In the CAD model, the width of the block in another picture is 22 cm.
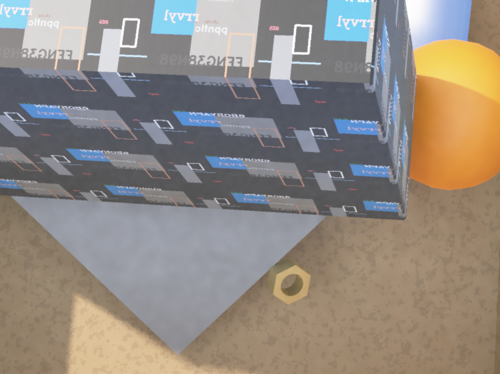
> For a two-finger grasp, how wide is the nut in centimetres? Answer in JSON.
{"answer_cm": 2}
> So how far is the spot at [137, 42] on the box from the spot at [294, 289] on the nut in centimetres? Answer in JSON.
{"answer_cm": 22.3}
